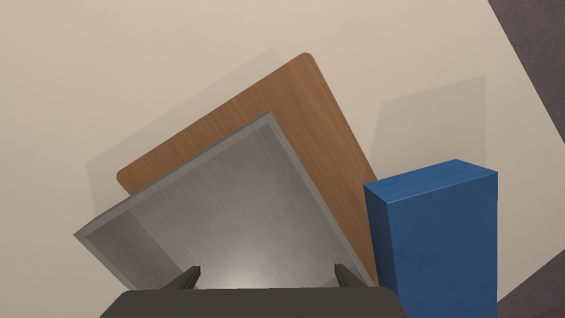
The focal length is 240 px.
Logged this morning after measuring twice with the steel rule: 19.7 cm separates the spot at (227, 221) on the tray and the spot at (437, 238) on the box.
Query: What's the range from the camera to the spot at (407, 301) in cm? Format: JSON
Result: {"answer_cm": 23.6}
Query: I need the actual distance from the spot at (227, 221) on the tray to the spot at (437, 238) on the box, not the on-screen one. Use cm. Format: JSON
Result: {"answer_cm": 19.7}
